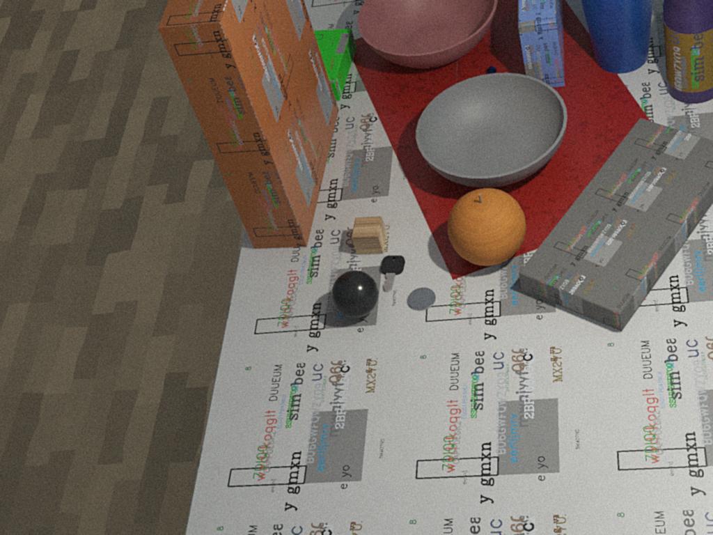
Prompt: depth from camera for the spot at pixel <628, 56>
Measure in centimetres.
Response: 122.1 cm

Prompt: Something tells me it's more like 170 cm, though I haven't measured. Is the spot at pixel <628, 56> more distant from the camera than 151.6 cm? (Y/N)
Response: N

